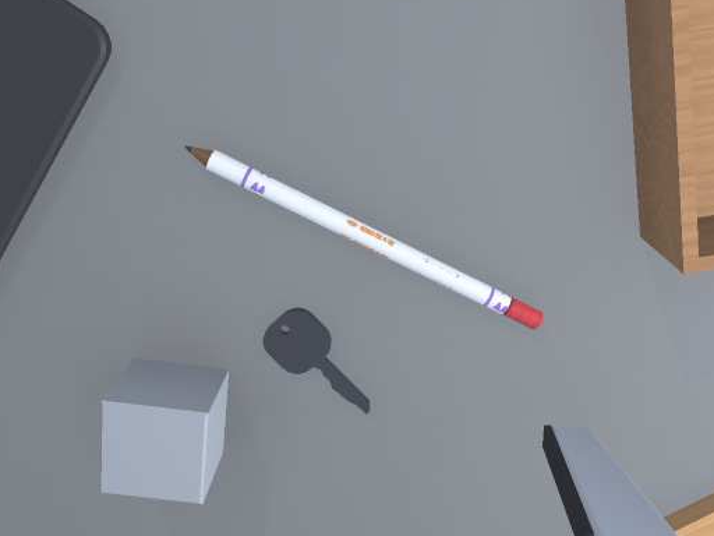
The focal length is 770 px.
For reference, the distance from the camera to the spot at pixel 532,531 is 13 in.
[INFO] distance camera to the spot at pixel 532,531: 13 in
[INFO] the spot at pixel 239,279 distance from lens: 12 in
